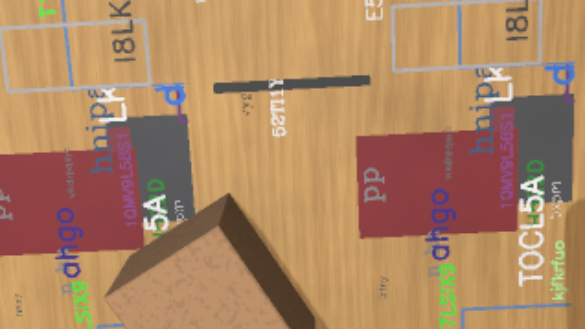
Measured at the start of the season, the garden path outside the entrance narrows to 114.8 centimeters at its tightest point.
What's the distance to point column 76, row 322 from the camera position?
37.4 centimeters

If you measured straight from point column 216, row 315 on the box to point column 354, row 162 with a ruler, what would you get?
8.9 centimeters

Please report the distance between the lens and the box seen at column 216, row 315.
31.8 centimeters

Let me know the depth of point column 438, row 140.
35.7 centimeters

